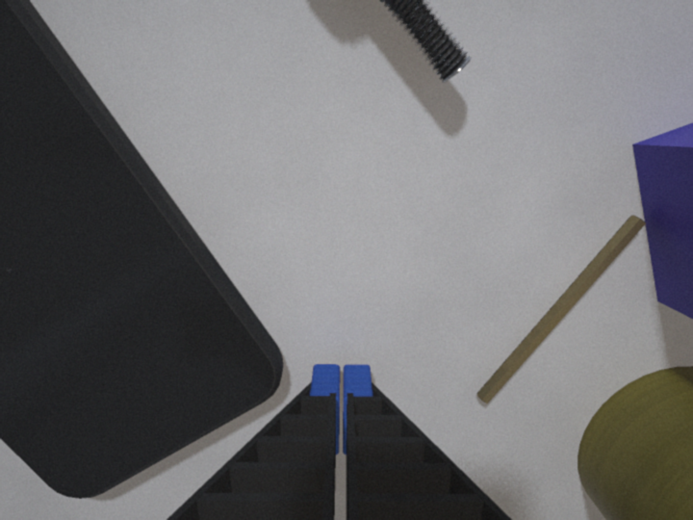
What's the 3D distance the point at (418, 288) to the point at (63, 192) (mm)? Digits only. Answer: 90
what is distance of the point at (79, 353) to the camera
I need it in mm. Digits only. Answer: 114
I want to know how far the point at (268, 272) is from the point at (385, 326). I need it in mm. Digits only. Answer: 36
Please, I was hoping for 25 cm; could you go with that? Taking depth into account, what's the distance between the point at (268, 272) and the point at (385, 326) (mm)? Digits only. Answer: 36
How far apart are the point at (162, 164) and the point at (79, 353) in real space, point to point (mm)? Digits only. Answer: 52
